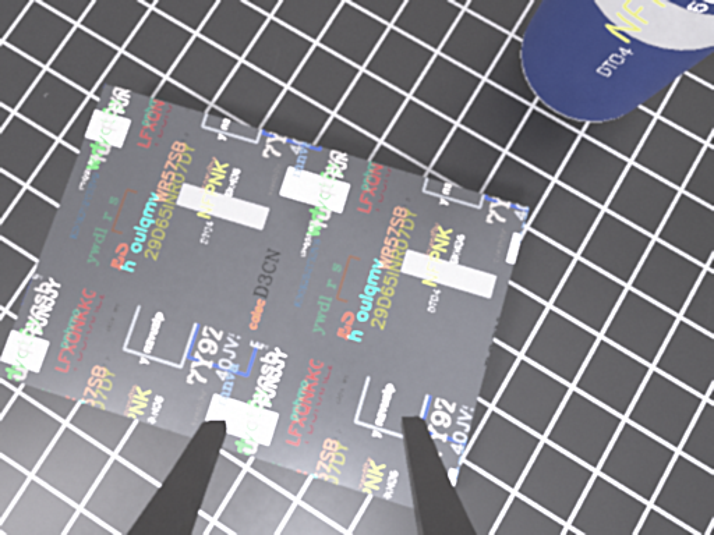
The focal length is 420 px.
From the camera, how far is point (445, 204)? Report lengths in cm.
Around 20.5 cm.

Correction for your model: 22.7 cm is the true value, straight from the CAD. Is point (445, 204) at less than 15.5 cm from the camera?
no

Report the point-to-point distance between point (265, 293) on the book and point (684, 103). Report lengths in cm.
Straight line: 27.1 cm.

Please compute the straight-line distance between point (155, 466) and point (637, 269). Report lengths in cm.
29.6 cm

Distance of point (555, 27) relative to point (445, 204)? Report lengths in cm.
Straight line: 10.1 cm.

